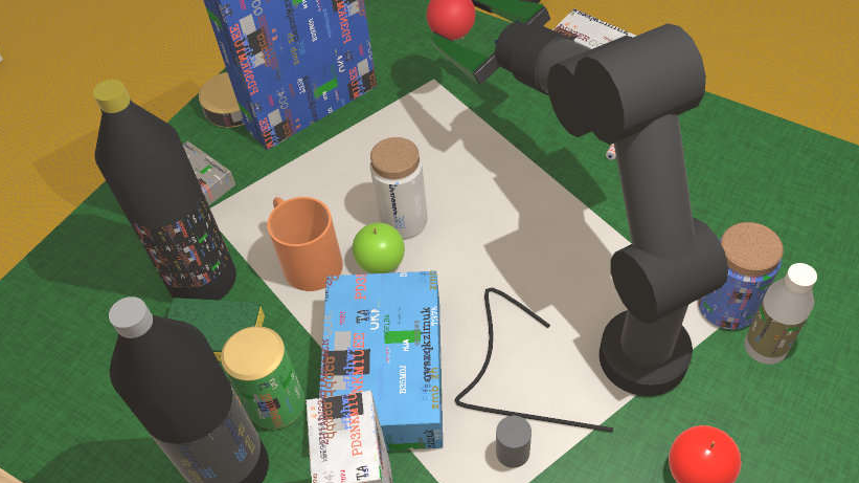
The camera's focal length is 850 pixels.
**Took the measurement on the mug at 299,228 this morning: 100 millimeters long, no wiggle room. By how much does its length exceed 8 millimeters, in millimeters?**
92 millimeters

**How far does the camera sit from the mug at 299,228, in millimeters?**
around 937 millimeters

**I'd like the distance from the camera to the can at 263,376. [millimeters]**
around 758 millimeters

